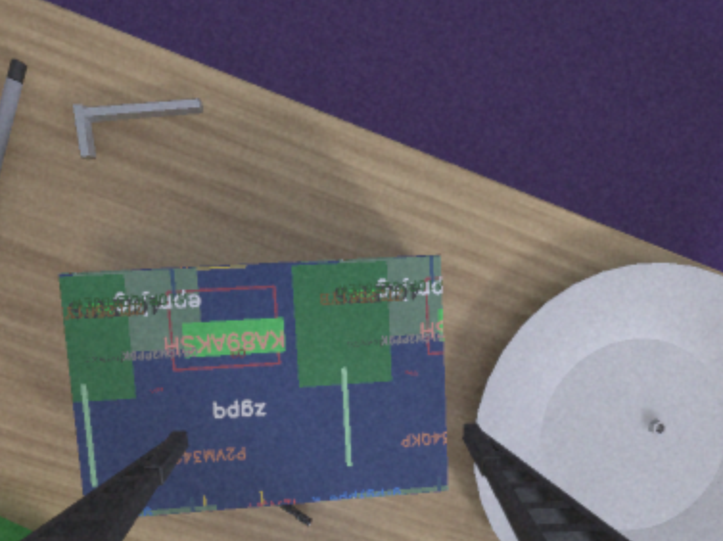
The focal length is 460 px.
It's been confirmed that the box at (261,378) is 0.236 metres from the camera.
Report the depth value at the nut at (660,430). Approximately 0.316 metres.
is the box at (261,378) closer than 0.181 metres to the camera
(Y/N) N.
